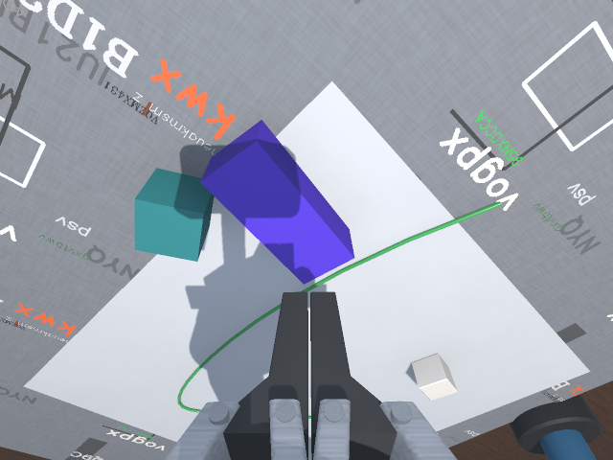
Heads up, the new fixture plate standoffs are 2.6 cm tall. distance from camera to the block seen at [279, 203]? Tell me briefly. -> The block seen at [279, 203] sits 20.3 cm from the camera.
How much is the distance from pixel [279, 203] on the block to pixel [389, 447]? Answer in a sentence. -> Between pixel [279, 203] on the block and pixel [389, 447], the distance is 14.1 cm.
